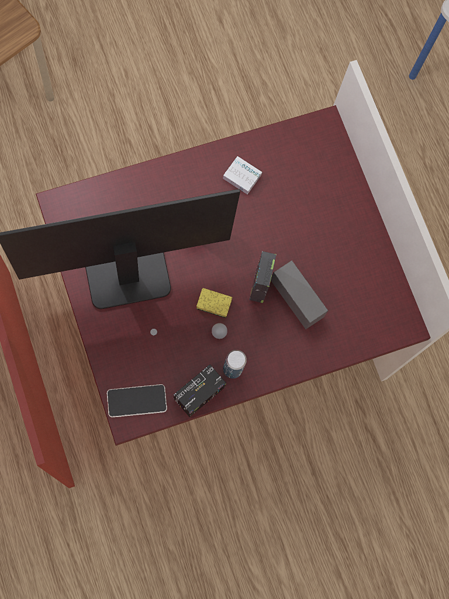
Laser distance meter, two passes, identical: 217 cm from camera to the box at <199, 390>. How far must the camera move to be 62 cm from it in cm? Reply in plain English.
That would be 155 cm.

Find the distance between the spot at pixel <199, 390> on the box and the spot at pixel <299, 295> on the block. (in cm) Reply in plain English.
It comes to 33 cm.

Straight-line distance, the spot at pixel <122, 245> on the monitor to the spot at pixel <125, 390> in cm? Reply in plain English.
37 cm

